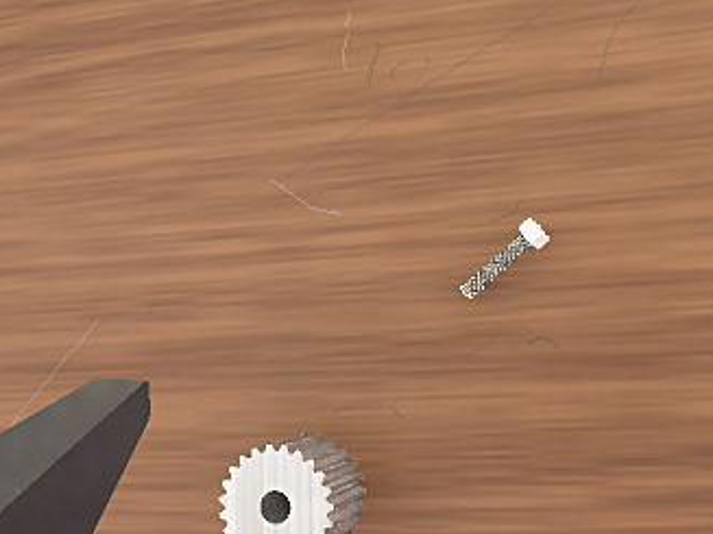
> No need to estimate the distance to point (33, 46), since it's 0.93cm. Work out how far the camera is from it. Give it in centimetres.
0.93cm can't be right. It looks like about 22.3cm.
